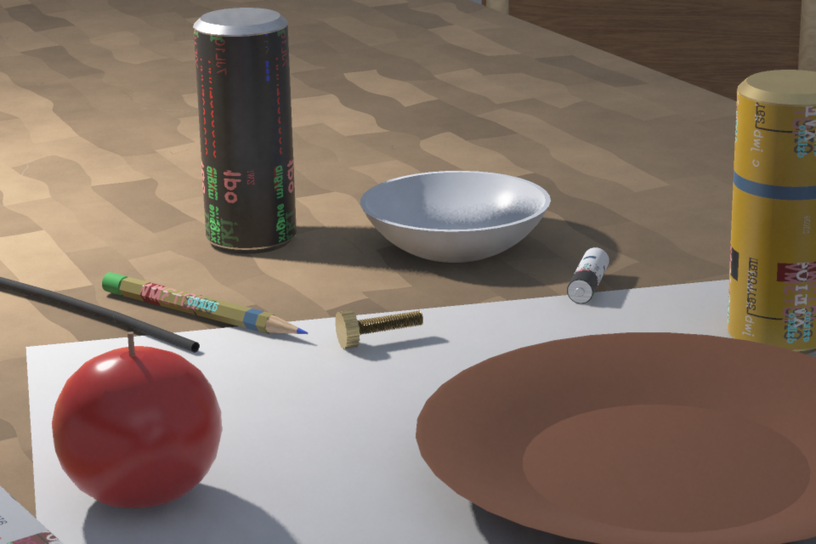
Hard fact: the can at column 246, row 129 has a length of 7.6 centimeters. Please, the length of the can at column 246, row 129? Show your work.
Real span ~ 7.6 cm (your figure)
No estimate is needed, so the answer is 7.6 cm.
